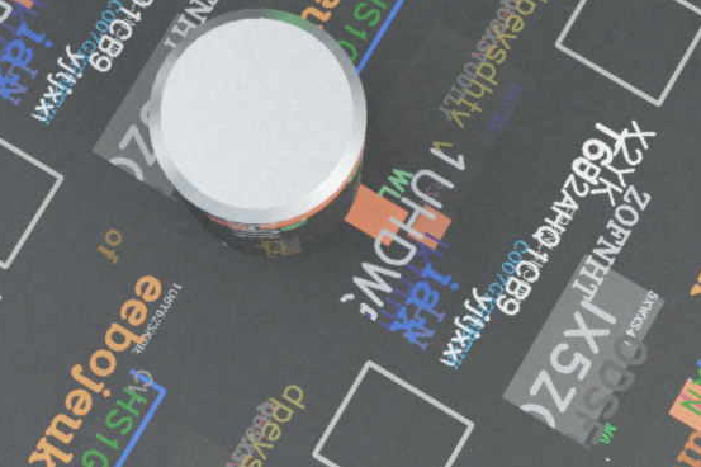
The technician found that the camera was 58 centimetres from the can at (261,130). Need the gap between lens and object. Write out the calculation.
Depth = 58.0 cm, as given
No estimate is needed, so the answer is 58.0 cm.
